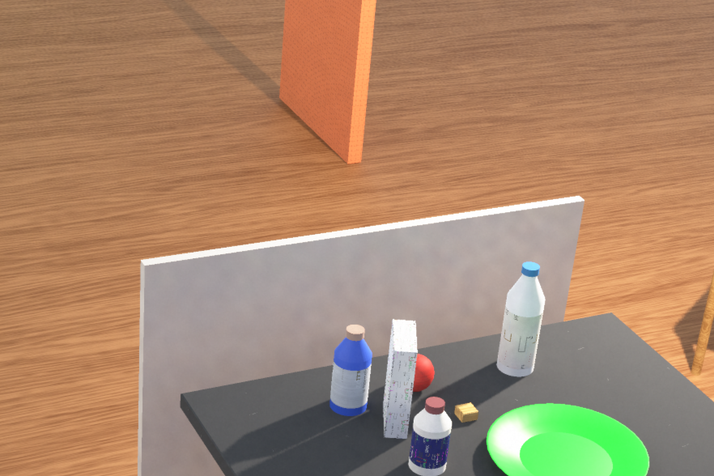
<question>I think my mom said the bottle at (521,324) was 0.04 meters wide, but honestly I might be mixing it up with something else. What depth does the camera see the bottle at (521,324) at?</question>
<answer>about 2.64 meters</answer>
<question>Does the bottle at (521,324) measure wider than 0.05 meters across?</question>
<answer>yes</answer>
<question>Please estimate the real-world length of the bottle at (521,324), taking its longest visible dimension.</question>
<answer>about 0.21 meters</answer>
